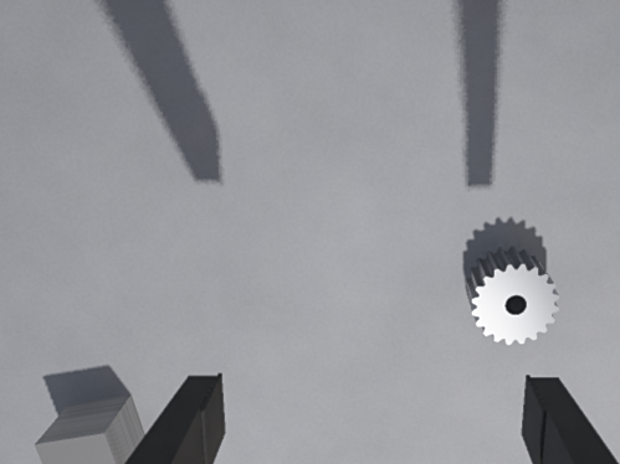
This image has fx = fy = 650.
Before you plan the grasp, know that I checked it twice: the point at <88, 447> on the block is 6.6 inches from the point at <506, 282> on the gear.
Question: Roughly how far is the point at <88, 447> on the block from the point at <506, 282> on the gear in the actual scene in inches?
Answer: 6.6 inches

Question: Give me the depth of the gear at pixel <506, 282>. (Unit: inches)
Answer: 8.9 inches

